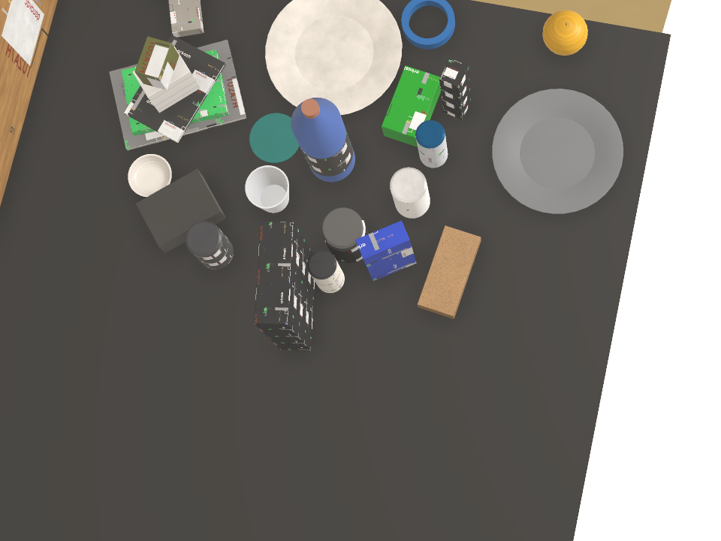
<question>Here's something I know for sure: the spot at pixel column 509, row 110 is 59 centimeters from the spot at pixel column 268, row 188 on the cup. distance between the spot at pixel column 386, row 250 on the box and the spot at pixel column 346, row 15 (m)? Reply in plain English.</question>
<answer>It comes to 0.68m.</answer>
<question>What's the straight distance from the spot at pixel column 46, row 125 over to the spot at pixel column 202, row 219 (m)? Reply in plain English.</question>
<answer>0.48m</answer>
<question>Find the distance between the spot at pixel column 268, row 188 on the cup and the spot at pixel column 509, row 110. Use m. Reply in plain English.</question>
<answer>I get 0.59m.</answer>
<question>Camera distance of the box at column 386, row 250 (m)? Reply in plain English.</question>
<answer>3.03m.</answer>
